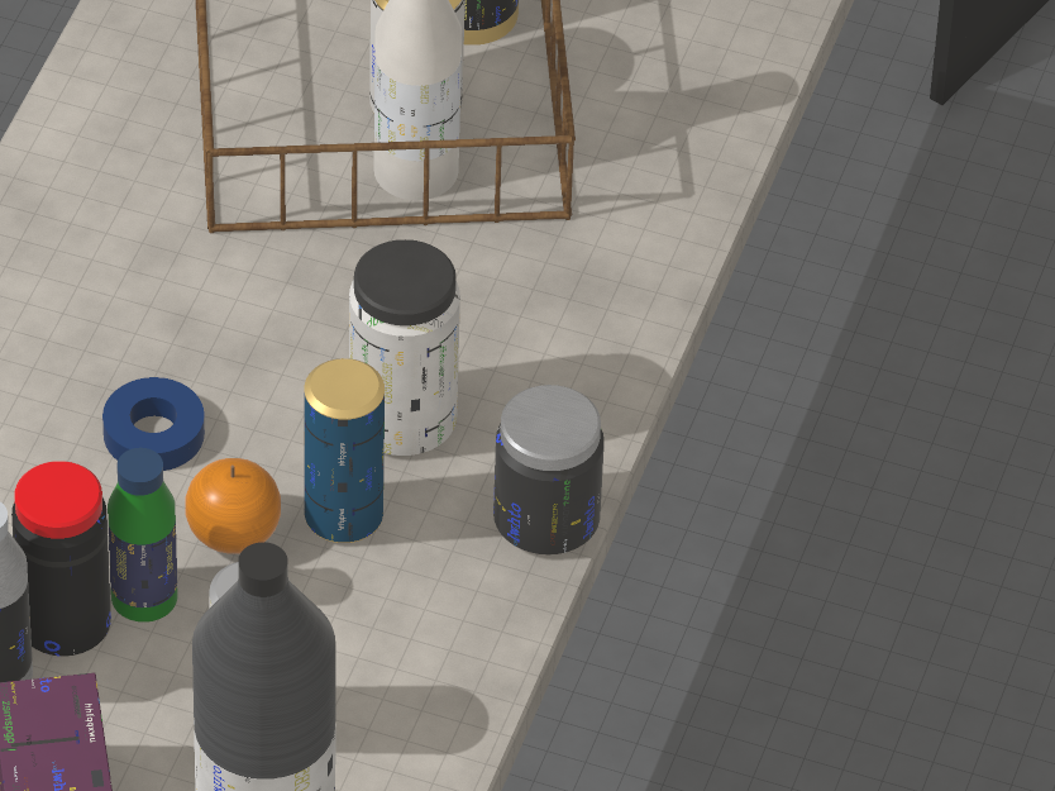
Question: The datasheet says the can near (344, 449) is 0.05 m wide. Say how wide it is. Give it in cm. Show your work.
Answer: Actual size = 5.0 cm, as given
Answer: 5.0 cm
